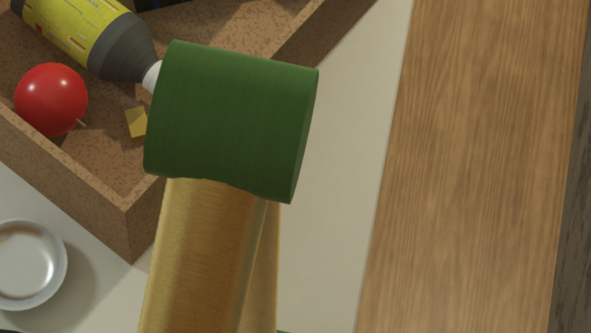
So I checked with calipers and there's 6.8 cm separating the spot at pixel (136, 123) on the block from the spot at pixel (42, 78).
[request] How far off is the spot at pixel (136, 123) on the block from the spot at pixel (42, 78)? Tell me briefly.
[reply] 6.8 cm
